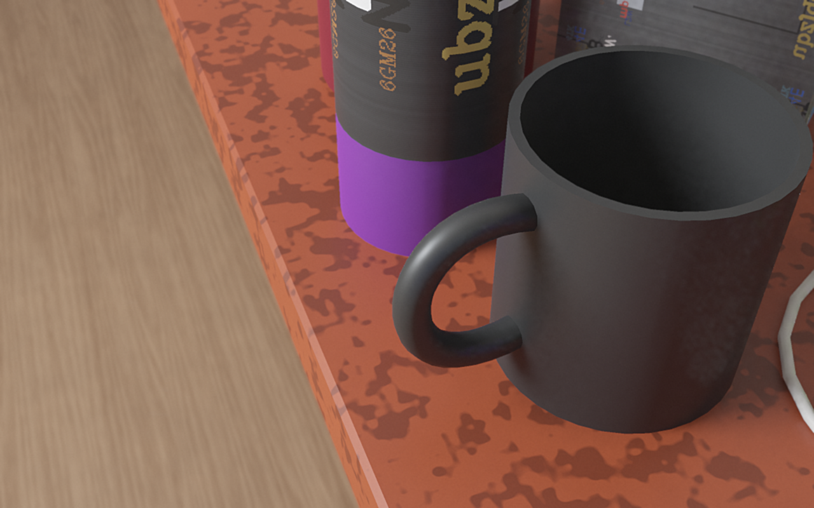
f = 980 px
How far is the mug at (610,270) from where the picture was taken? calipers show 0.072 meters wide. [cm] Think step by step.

Physical size ≈ 7.2 cm, as given
Edge pixels: (502, 182), (765, 290)
Apparent size = √((765 − 502)² + (290 − 182)²) = 284 px
Depth = focal length × physical size / apparent size = 980 × 7.2 / 284 = 24.8 cm
